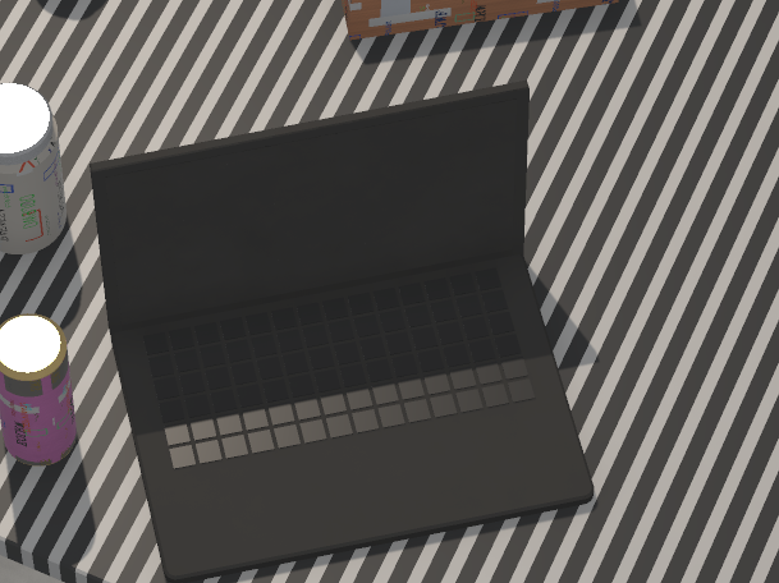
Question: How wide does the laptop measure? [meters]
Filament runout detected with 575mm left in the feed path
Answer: approx. 0.31 meters

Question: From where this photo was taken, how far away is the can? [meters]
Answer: approx. 2.44 meters

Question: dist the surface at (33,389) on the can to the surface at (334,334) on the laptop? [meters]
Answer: approx. 0.25 meters

